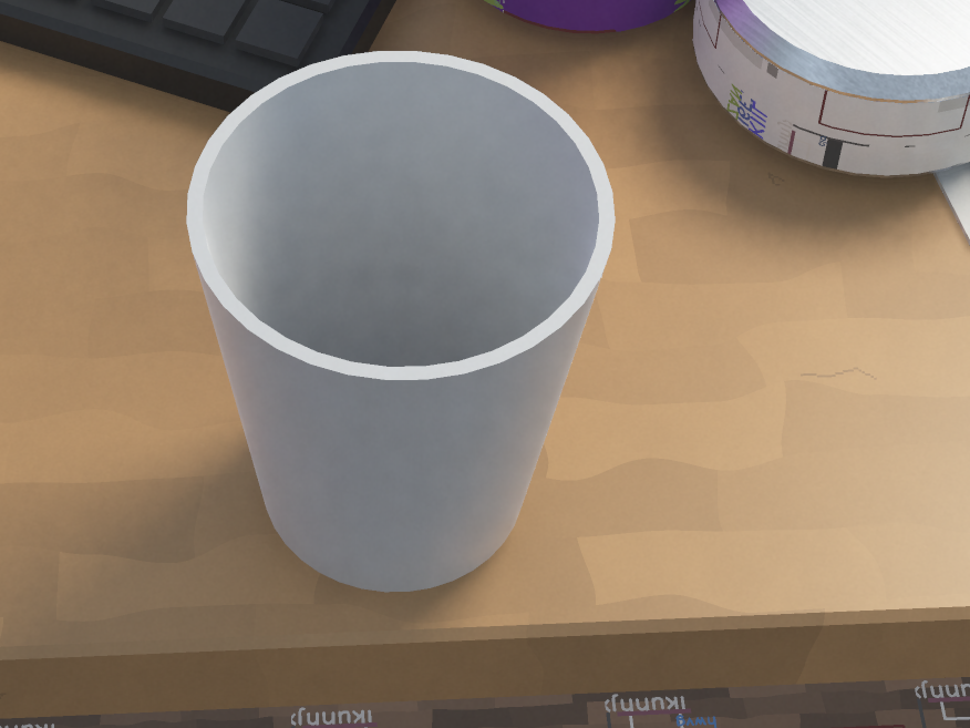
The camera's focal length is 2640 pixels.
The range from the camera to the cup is 56.2 cm.
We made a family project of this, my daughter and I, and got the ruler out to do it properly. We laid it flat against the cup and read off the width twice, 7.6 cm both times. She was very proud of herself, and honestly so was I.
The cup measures 7.6 cm across.
